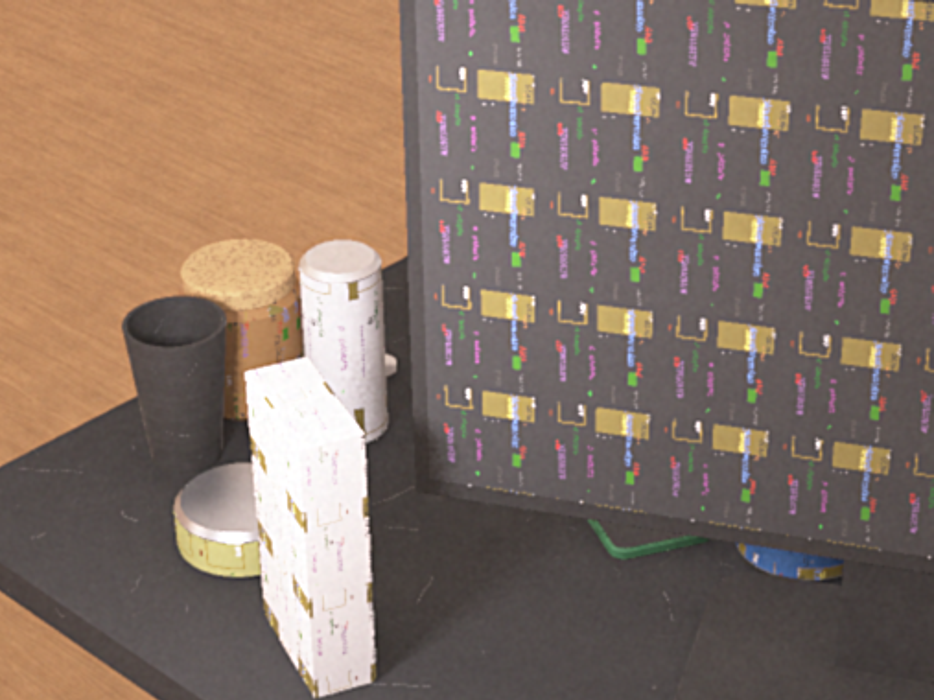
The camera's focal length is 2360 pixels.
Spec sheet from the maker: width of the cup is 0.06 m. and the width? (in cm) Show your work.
Actual size = 6.0 cm (your figure)
There's nothing to calculate: the width is 6.0 cm.
